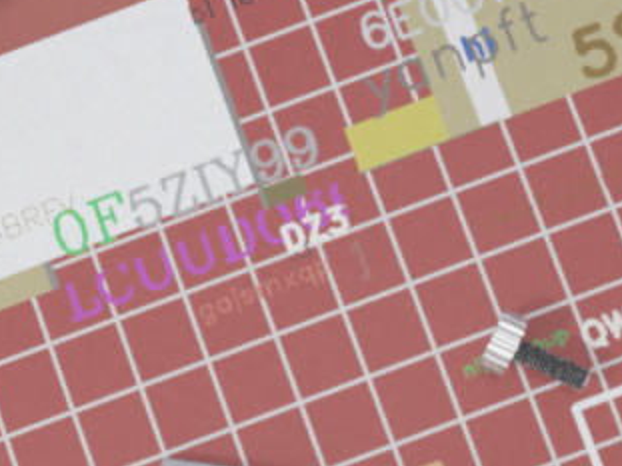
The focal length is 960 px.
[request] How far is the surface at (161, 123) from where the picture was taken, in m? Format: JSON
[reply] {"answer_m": 0.243}
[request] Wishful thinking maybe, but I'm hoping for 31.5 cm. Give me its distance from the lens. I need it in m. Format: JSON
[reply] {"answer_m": 0.243}
